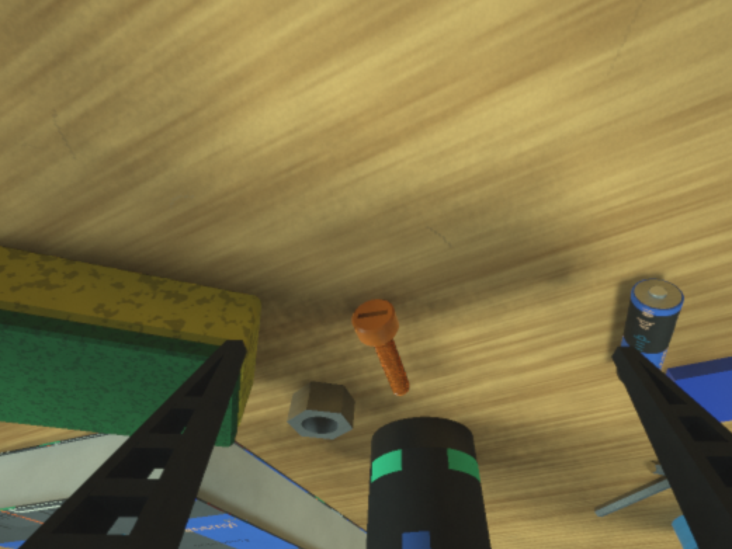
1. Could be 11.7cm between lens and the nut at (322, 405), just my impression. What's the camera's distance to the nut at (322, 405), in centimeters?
around 16.3cm
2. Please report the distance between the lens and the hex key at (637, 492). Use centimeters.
around 24.6cm
